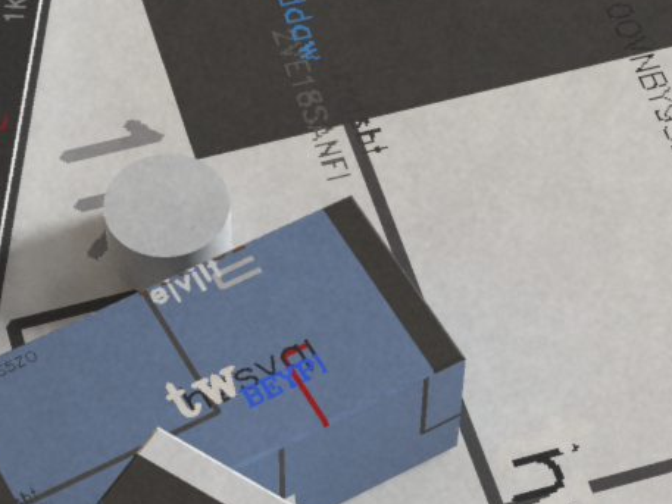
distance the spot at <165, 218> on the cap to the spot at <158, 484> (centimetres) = 11.5
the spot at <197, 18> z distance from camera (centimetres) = 60.1
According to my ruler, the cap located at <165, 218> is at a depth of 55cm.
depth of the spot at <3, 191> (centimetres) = 55.6
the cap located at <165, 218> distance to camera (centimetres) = 55
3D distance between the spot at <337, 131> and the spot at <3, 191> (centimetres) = 8.2
